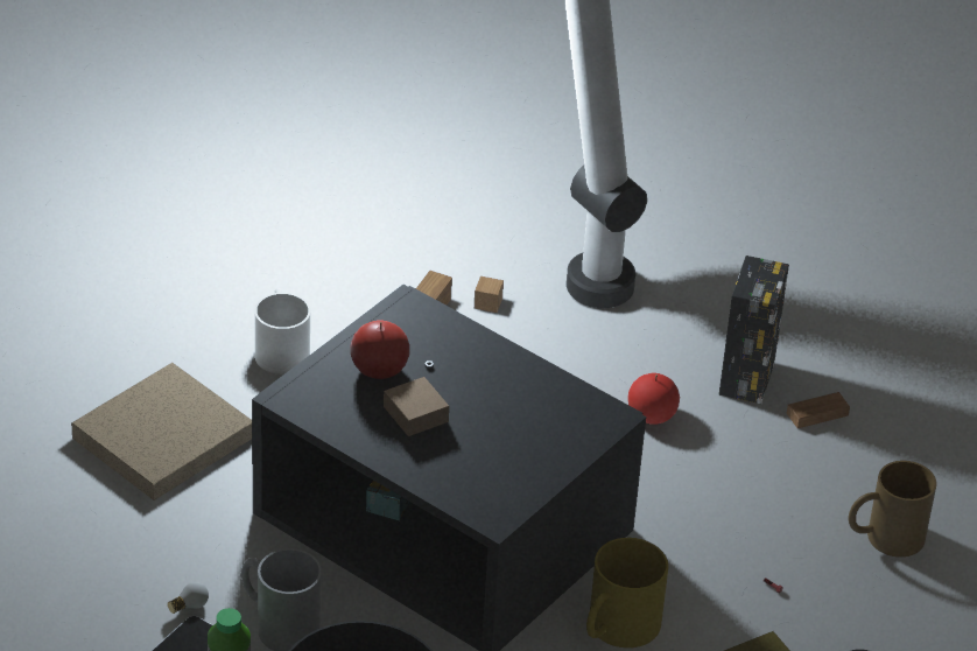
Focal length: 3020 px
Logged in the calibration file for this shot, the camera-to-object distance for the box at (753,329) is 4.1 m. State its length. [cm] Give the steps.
Distance from the camera ≈ 410.0 cm (as stated)
Edges: (742, 399), (763, 259)
Apparent span = sqrt((763 - 742)^2 + (399 - 259)^2) = 142 px
Physical span = distance from the camera * apparent span / focal length = 410.0 * 142 / 3020 = 19.3 cm
